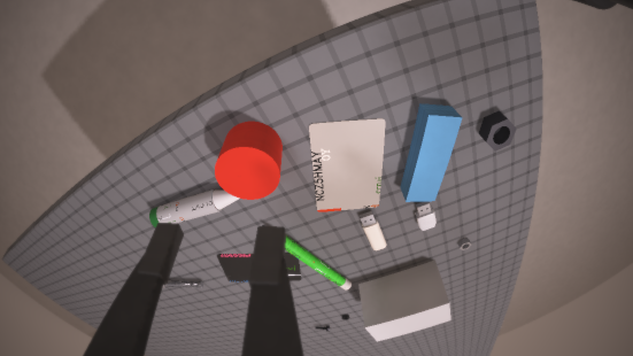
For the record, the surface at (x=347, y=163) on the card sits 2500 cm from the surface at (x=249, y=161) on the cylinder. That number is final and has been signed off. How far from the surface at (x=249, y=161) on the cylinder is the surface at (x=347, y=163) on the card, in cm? About 7.9 cm, going by the photo. Is 2500 cm a typo?
